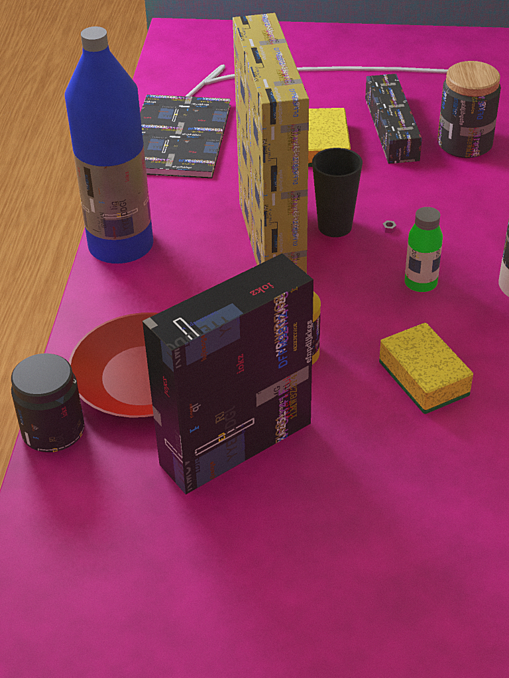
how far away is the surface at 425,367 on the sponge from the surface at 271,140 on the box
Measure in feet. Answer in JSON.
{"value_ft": 1}
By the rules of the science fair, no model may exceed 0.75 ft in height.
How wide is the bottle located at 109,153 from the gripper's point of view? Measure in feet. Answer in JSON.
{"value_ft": 0.3}
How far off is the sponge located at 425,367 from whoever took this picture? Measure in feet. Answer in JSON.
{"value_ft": 4.3}
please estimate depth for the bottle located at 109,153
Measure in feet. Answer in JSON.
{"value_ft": 4.6}
